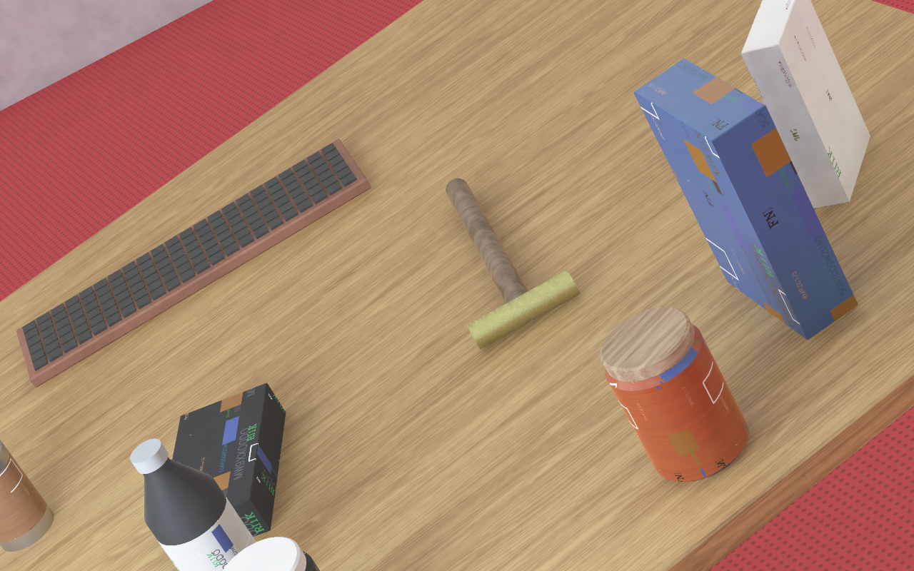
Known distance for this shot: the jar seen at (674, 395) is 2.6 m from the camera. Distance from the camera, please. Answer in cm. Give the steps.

Depth ≈ 260.0 cm (from the question)
Answer: 260.0 cm
